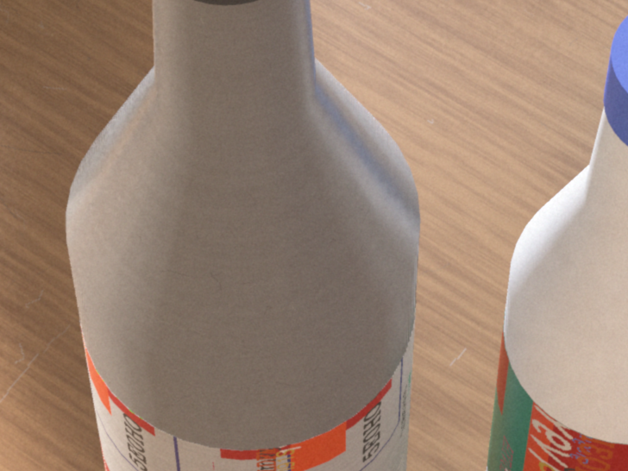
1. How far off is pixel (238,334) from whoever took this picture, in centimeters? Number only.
53.4
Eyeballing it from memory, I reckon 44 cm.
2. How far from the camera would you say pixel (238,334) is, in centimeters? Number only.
53.4
